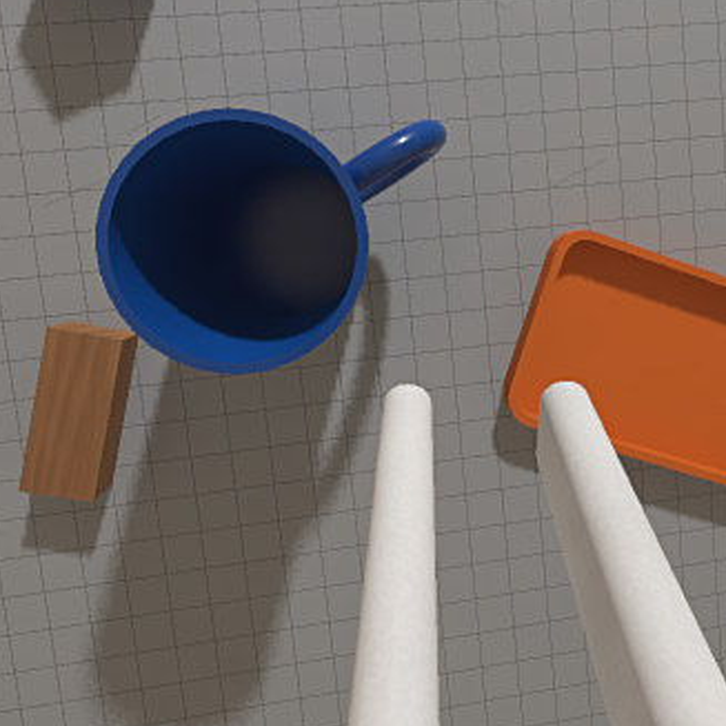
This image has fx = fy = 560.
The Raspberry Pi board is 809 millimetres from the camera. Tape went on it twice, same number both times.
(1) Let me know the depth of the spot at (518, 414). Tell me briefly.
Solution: It's roughly 242 millimetres from the lens.
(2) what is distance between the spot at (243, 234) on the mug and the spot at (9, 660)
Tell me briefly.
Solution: Roughly 209 millimetres.
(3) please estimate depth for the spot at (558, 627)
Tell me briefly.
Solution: The depth is 277 millimetres.
